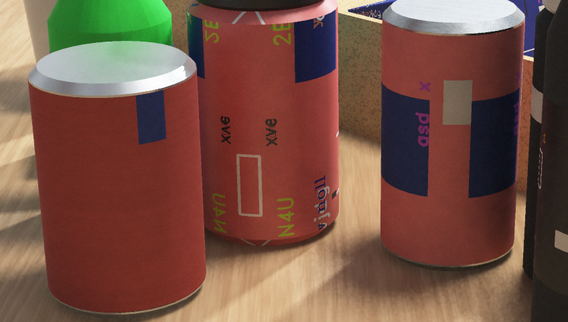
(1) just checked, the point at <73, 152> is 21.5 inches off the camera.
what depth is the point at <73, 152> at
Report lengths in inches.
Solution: 21.5 inches
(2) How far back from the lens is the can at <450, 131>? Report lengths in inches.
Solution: About 23 inches
